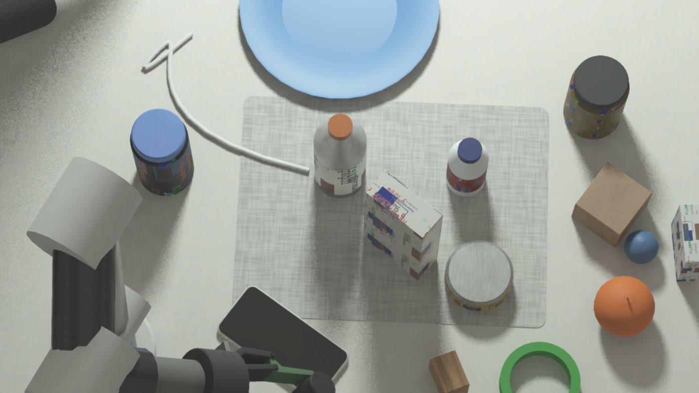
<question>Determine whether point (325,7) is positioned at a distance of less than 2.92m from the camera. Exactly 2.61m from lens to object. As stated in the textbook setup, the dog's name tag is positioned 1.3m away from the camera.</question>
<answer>yes</answer>
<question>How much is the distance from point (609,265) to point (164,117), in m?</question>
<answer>I get 0.51m.</answer>
